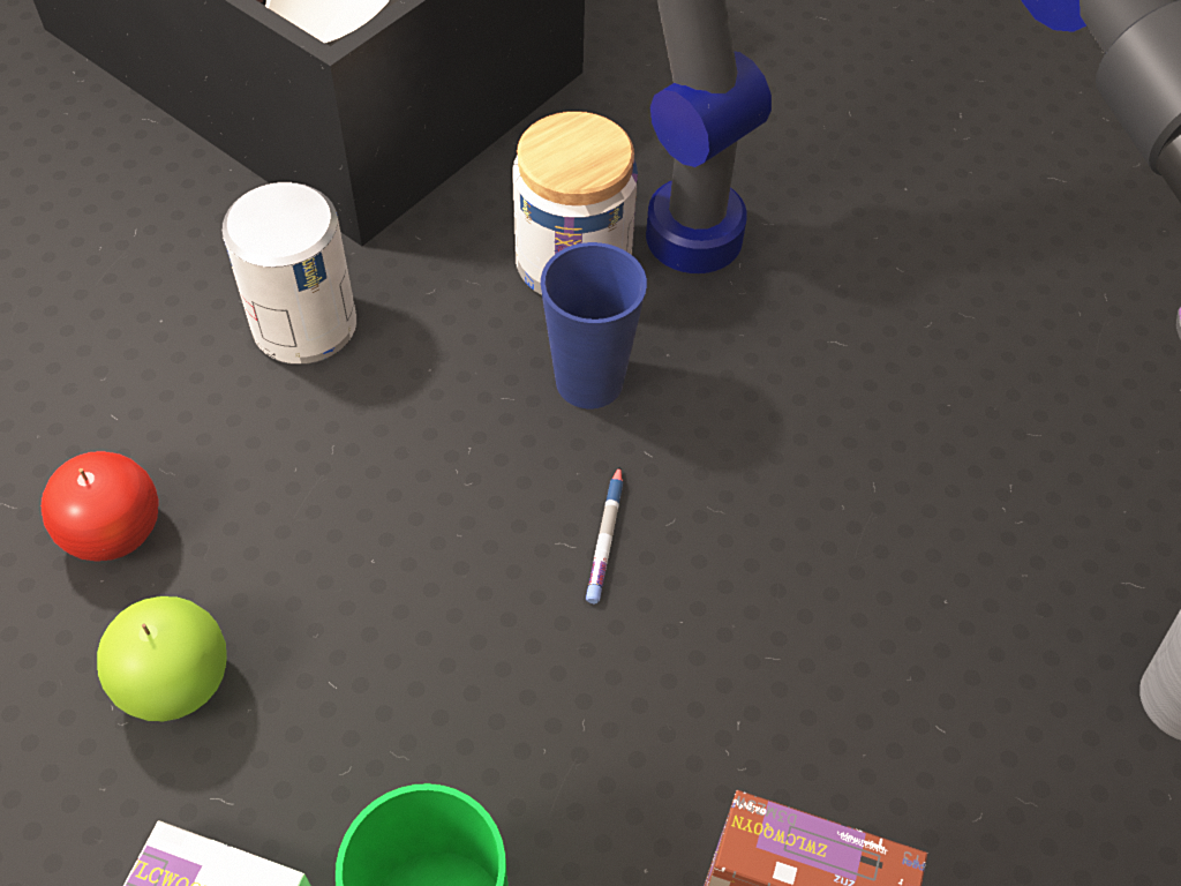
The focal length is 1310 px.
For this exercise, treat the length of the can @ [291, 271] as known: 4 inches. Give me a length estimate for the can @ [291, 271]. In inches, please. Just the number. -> 4
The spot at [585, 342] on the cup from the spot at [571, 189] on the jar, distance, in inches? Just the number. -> 3.5
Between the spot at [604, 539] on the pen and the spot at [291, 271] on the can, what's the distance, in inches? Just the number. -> 8.5
